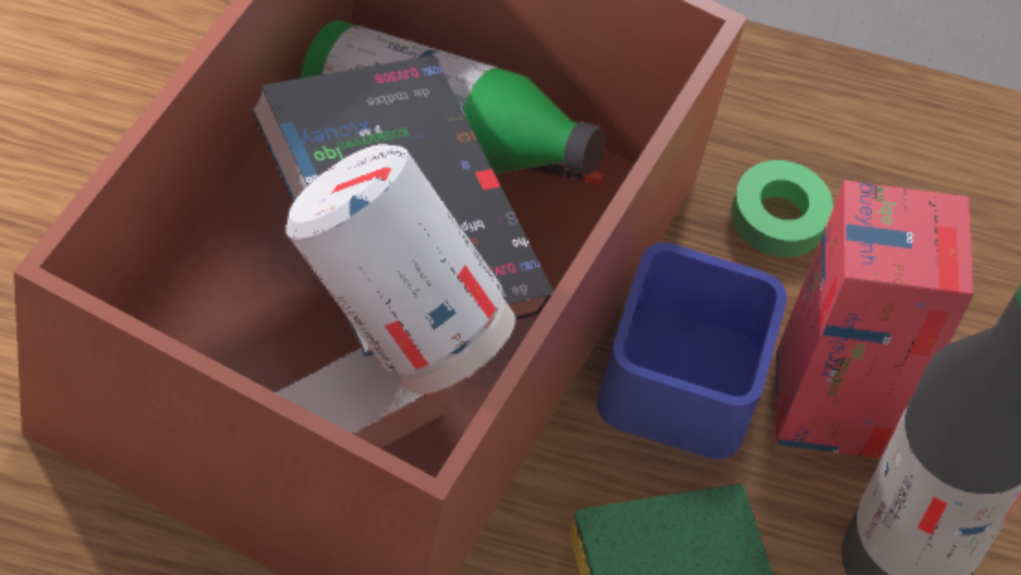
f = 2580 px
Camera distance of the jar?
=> Roughly 1.36 meters.
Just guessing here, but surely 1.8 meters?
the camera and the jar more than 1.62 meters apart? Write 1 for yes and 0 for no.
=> 0
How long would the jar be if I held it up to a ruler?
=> Roughly 0.13 meters.
